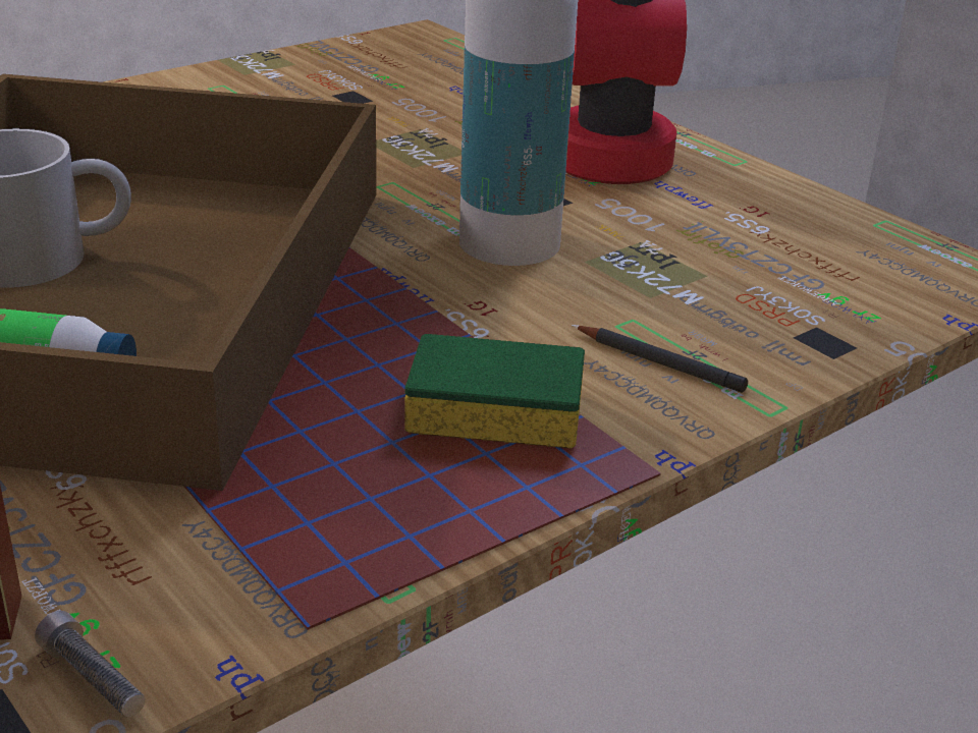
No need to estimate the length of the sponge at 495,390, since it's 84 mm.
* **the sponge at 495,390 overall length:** 84 mm
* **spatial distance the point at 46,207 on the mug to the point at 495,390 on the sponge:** 294 mm
